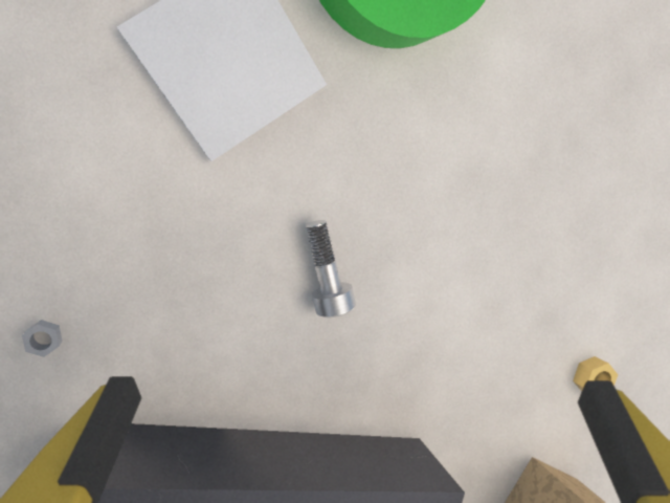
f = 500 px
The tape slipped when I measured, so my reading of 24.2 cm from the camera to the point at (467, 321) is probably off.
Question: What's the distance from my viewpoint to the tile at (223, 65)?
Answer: 15.8 cm

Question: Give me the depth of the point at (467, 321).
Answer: 21 cm

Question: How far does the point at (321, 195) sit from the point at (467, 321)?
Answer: 8.4 cm

